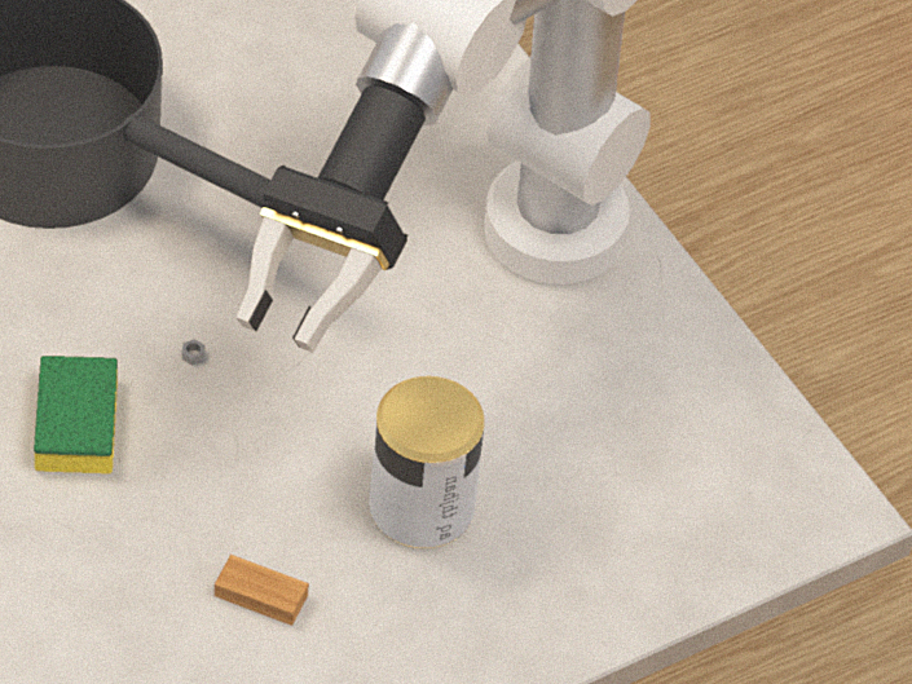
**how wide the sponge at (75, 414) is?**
0.06 m

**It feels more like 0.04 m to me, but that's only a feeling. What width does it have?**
0.06 m

